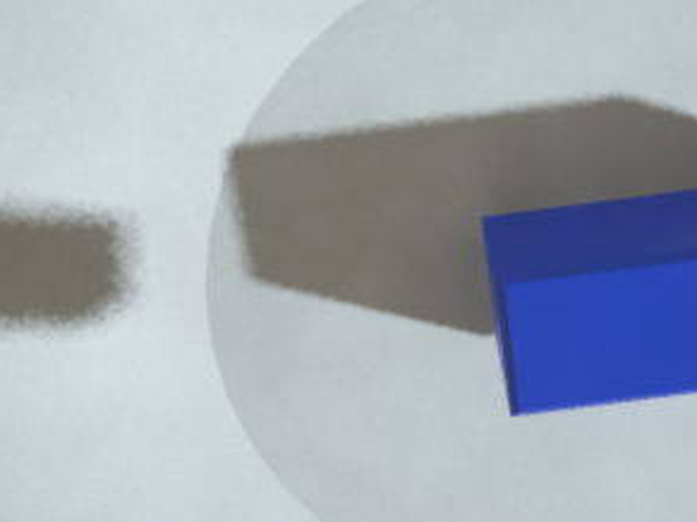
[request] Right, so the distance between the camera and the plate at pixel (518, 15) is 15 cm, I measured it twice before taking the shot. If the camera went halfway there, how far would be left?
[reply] 7.5 cm
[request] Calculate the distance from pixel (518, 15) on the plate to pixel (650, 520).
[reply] 9.2 cm
